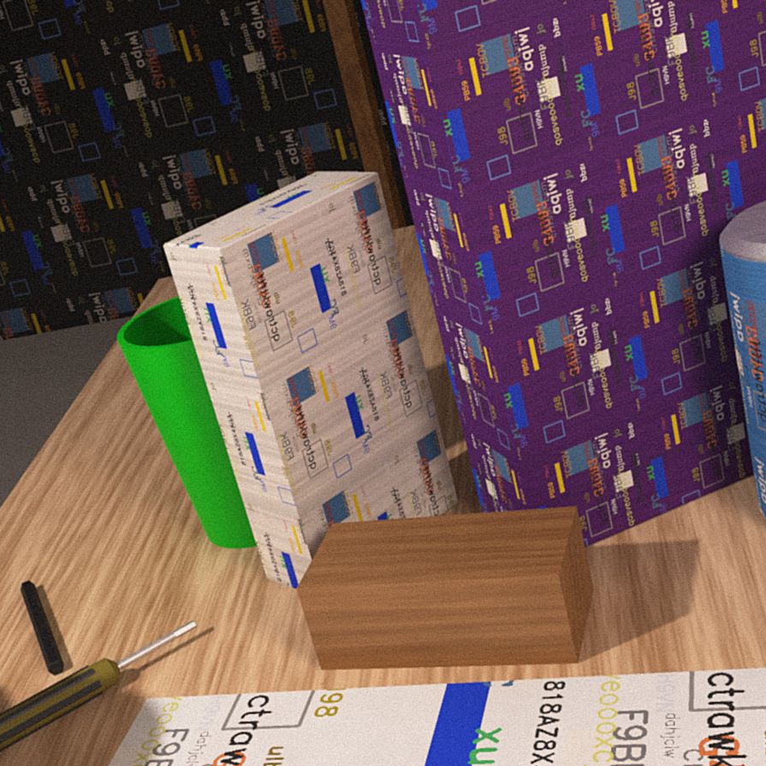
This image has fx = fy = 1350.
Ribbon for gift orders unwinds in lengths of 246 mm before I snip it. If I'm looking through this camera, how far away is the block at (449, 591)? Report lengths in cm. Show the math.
Physical size ≈ 11.1 cm
Edge pixels: (301, 604), (592, 583)
Apparent size = √((592 - 301)² + (604 - 583)²) = 292 px
Depth = focal length × physical size / apparent size = 1350 × 11.1 / 292 = 51.3 cm
